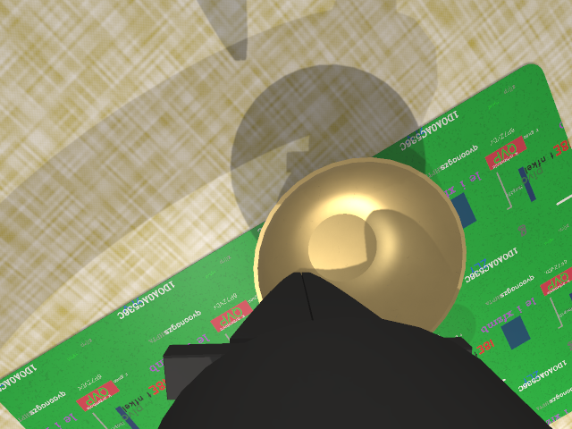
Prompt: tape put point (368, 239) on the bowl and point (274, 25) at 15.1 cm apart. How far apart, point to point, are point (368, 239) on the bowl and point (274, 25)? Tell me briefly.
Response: 15.1 cm

